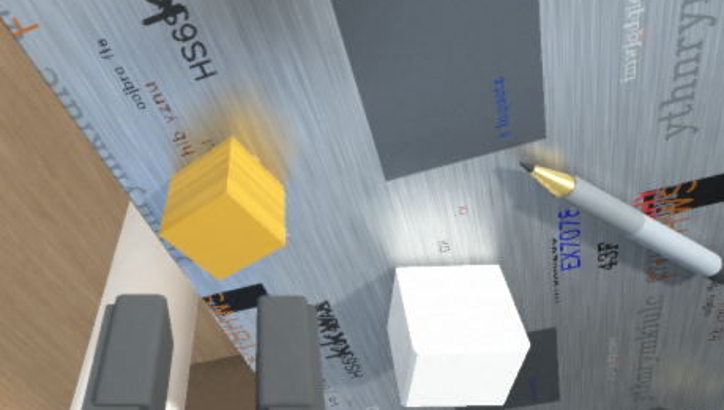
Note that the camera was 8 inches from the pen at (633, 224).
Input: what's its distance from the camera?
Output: 8 inches
